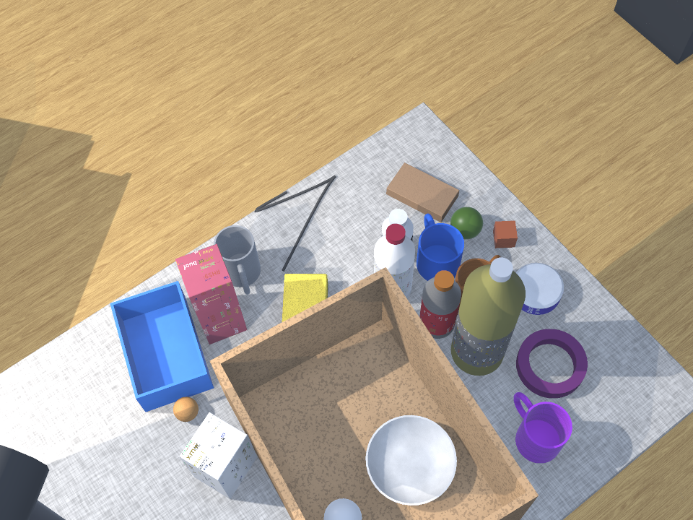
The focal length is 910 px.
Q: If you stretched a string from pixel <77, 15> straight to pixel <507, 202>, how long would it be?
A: Around 1.81 m.
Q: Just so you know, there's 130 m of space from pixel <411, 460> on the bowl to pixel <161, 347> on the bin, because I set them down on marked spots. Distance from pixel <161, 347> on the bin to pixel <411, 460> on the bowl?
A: That 130 m doesn't fit this picture. I'd estimate 0.45 m.
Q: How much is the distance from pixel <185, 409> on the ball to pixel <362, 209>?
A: Around 0.48 m.
